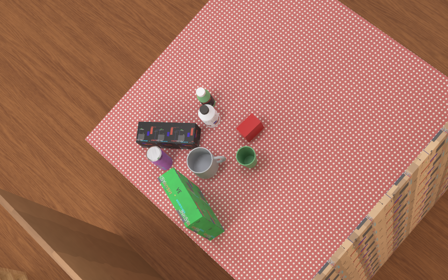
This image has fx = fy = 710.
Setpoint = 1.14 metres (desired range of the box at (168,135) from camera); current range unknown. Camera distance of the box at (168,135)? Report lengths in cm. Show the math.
Actual span ≈ 21.5 cm
Opposite edges: (136, 134), (199, 136)
Span in the image = √((199 − 136)² + (136 − 134)²) = 63 px
Distance from the camera = focal length × actual span ÷ span in the image = 710 × 21.5 ÷ 63 = 242.3 cm
